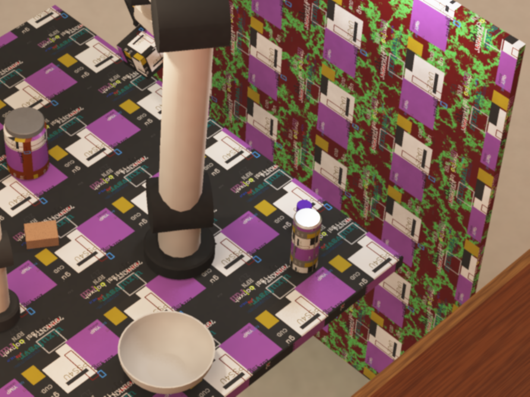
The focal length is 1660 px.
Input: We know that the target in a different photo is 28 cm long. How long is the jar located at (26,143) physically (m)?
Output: 0.15
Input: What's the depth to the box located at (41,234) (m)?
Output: 3.23
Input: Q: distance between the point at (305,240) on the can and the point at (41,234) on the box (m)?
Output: 0.52
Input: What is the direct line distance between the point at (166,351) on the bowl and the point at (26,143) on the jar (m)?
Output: 0.53
